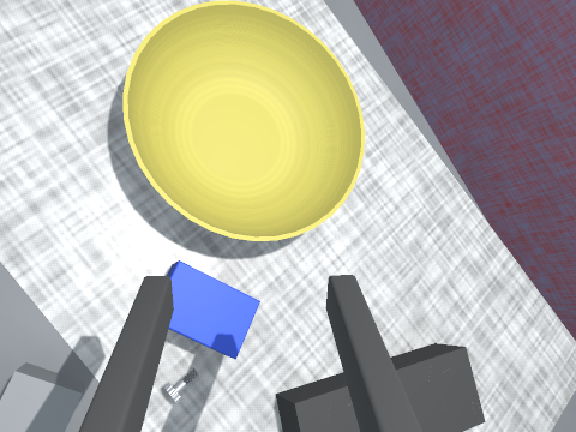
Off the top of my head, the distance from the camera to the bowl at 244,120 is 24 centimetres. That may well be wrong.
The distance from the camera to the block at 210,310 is 27 centimetres.
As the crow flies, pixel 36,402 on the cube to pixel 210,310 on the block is 10.6 centimetres.
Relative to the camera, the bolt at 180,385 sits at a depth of 27.3 centimetres.
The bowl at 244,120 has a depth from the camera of 33.5 centimetres.
